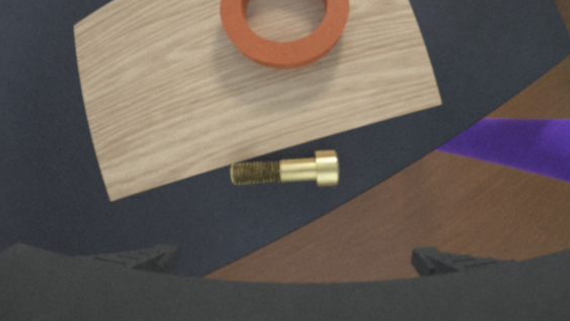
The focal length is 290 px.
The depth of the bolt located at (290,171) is 24.2cm.
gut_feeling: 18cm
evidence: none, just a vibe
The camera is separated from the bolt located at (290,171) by 24.2cm.
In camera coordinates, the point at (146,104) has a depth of 26.8cm.
